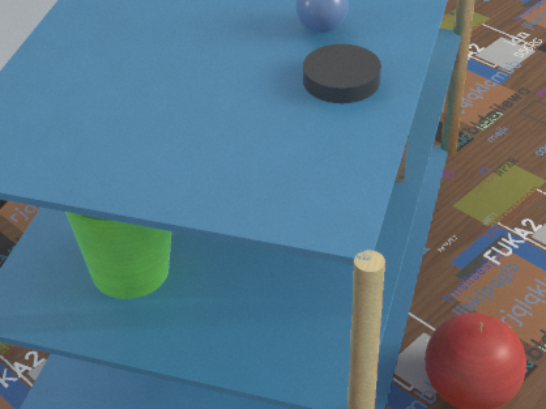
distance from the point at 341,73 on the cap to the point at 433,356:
28.2 cm.
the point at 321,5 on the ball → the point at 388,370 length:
34.7 cm.
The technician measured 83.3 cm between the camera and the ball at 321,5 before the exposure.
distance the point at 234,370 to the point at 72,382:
26.3 cm.
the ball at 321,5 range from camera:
83.3 cm.
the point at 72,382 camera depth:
100.9 cm.
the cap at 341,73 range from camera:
79.4 cm.
